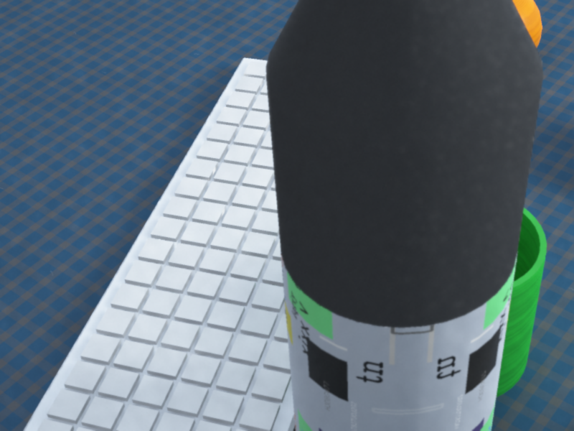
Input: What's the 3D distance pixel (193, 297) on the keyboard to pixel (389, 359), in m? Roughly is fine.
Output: 0.21 m
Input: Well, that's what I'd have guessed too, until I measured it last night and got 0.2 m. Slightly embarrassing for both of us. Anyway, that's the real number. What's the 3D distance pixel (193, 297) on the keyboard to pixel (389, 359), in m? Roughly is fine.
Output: 0.2 m
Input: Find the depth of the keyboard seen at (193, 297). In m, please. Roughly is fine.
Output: 0.51 m
